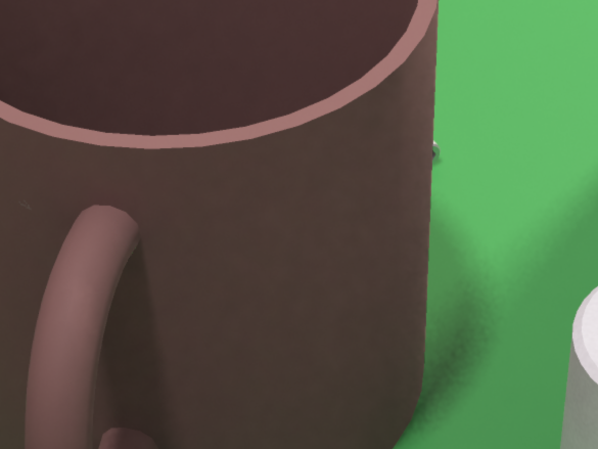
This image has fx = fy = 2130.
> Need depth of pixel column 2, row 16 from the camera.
approximately 37.7 cm
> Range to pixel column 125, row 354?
approximately 34.1 cm
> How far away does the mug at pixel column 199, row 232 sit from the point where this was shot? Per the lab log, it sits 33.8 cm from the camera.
33.8 cm
